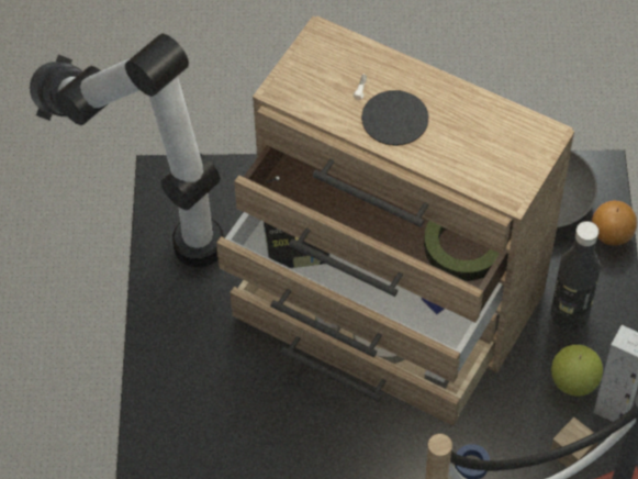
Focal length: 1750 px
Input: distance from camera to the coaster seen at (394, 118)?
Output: 2.36 meters.
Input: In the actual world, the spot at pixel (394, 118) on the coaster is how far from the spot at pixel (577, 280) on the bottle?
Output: 0.4 meters.
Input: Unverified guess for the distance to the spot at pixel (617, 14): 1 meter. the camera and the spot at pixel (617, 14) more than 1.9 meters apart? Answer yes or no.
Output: Yes.
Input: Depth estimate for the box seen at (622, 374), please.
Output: 2.46 meters.
